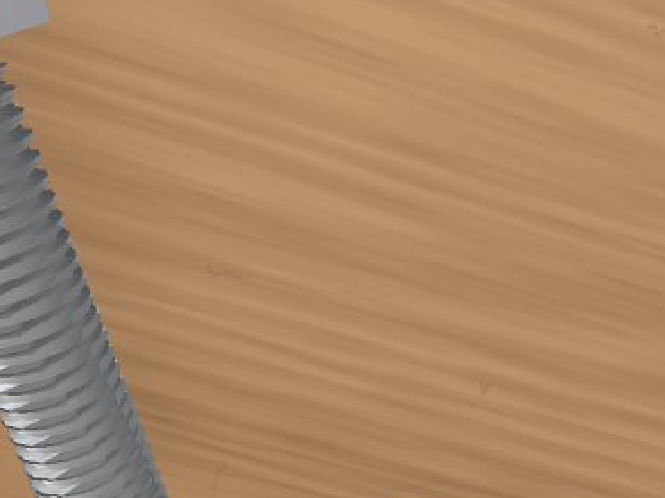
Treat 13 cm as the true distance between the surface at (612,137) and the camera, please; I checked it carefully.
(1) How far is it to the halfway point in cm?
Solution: 6.5
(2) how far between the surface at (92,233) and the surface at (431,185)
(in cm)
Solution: 5.5
